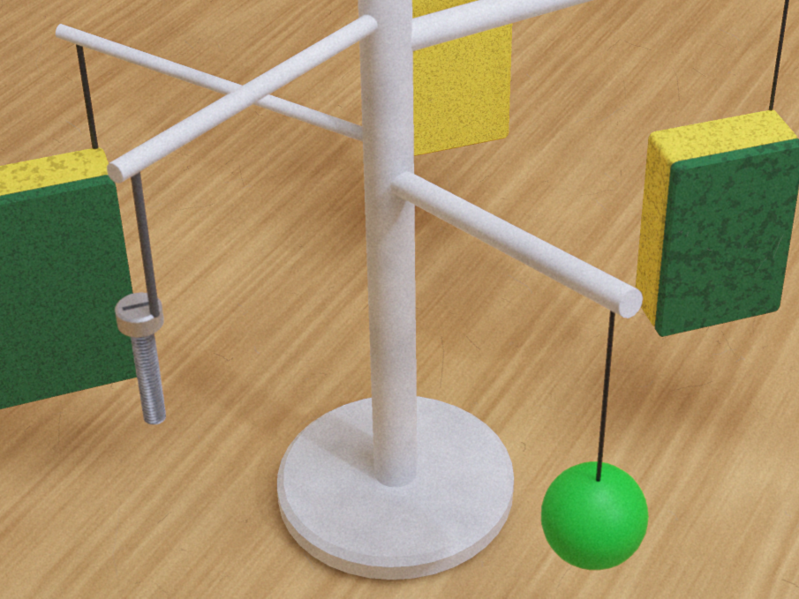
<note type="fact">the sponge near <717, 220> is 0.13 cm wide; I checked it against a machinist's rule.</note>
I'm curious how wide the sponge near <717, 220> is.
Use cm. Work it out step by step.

0.13 cm can't be right, so I'll go by the picture.
Depth ≈ 68.2 cm
Opposite edges: (642, 217), (792, 230)
Apparent span = √((792 − 642)² + (230 − 217)²) = 151 px
Focal length ≈ 1620 px
Actual span = depth × apparent span / focal length = 68.2 × 151 / 1620 = 6.4 cm
